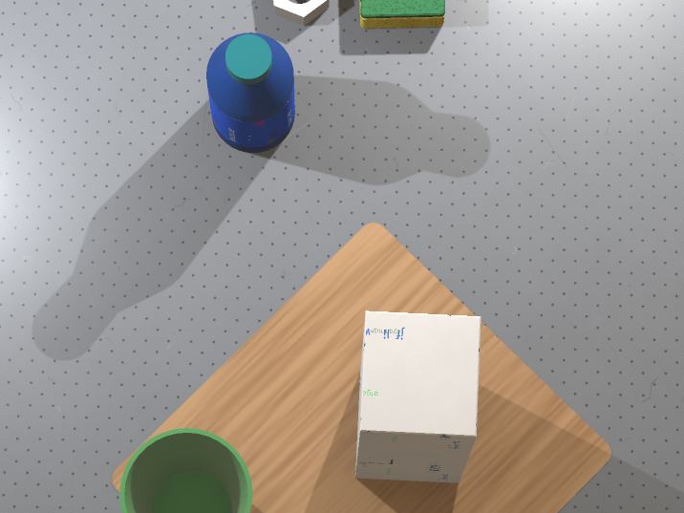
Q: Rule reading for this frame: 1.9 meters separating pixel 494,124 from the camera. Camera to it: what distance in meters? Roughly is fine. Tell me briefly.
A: The camera sees pixel 494,124 at a depth of 1.9 meters.
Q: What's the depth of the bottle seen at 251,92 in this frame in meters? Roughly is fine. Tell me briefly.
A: Measured from the camera, the bottle seen at 251,92 is 1.8 meters away.
